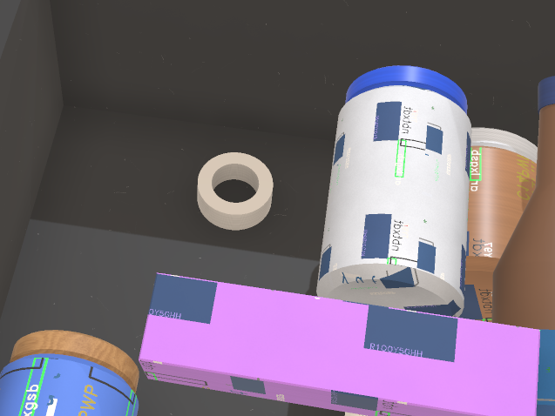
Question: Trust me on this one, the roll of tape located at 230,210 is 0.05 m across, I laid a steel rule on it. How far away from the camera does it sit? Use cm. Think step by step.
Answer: True span = 5.0 cm (as stated)
Endpoints: (198, 191), (272, 191)
Apparent span = 272 - 198 = 74 px
Focal length ~ 1180 px
Distance = focal length * true span / apparent span = 1180 * 5.0 / 74 = 79.7 cm
